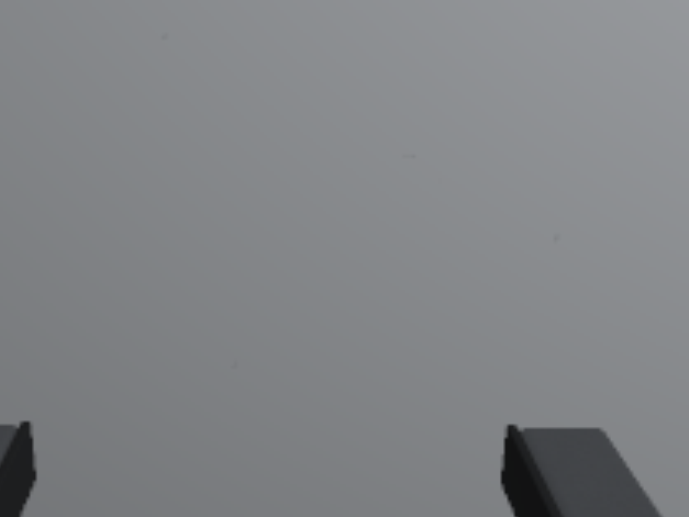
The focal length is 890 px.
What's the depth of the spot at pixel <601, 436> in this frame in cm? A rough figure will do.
about 14 cm
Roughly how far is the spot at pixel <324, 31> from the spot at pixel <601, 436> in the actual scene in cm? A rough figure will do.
about 11 cm
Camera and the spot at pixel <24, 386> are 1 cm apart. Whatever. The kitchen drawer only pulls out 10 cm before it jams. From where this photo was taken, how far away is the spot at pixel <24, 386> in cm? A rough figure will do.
1 cm can't be right. It looks like about 23 cm.
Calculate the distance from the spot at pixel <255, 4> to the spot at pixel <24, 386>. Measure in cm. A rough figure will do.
about 12 cm
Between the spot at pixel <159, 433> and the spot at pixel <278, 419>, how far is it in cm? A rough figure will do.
about 3 cm
